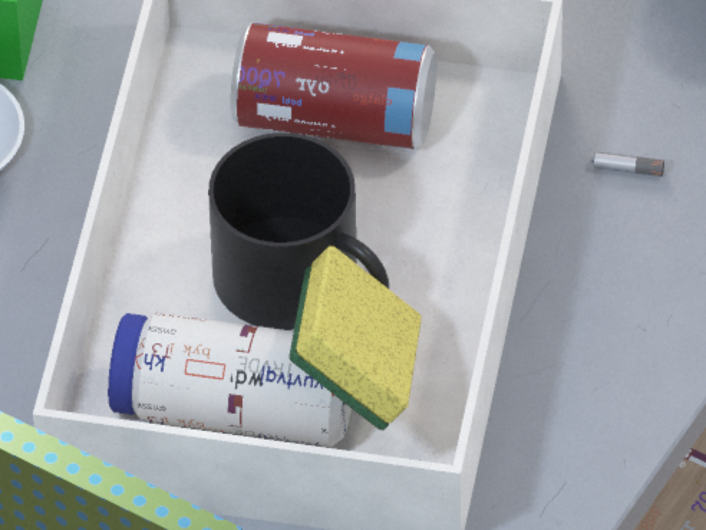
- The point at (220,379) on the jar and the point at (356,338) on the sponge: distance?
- 9 centimetres
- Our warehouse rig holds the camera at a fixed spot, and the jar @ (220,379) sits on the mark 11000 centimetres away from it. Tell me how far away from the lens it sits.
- 11000 centimetres can't be right. It looks like about 386 centimetres.
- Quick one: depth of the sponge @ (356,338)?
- 383 centimetres
